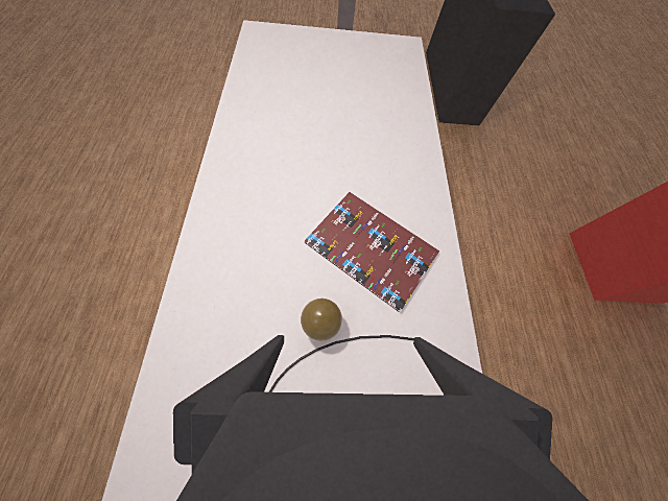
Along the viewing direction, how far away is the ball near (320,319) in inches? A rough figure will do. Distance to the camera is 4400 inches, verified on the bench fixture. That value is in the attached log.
That 4400 inches doesn't fit this picture. I'd estimate 15 inches.
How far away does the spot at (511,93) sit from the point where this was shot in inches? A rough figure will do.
77 inches.
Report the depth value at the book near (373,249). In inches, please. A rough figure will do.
20 inches.
